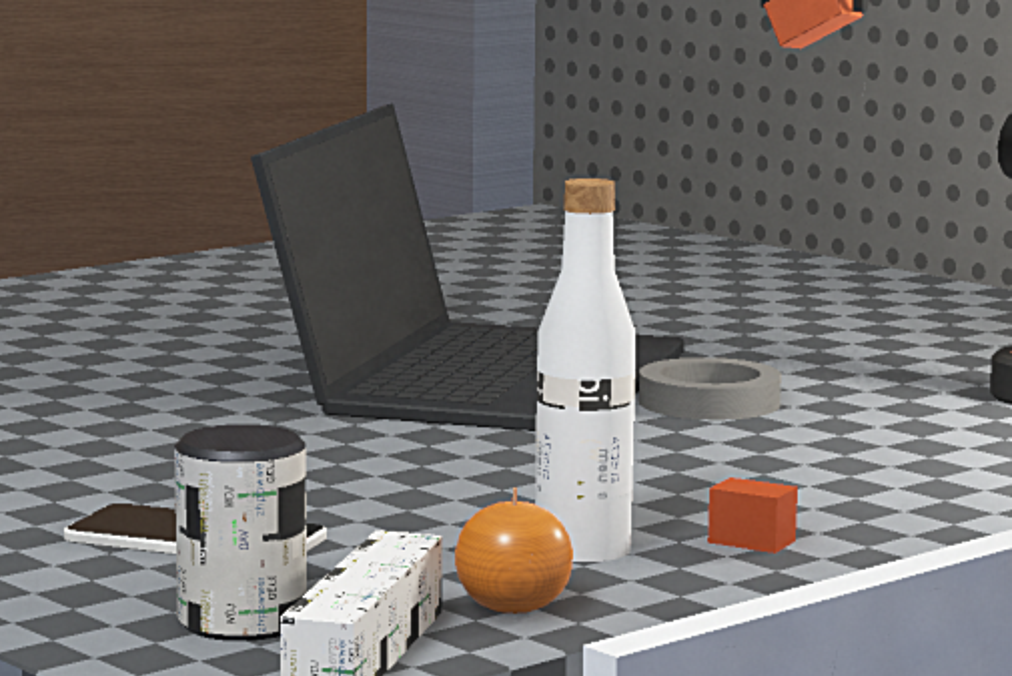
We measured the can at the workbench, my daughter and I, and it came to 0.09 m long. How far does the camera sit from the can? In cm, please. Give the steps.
True size = 9.0 cm (your figure)
Endpoints: (240, 424), (240, 640)
Size in the image = 640 - 424 = 216 px
Focal length ≈ 2910 px
Depth = focal length * true size / size in the image = 2910 * 9.0 / 216 = 121.2 cm
